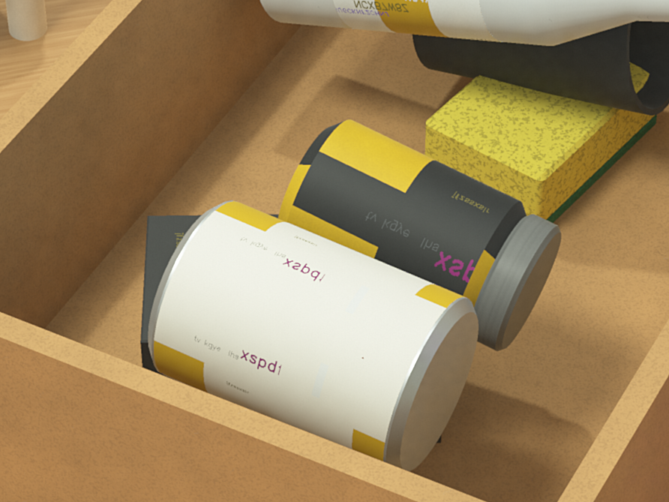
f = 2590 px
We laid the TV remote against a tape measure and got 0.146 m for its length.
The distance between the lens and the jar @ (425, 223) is 1.031 m.
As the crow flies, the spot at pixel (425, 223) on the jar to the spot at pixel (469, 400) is 0.114 m.
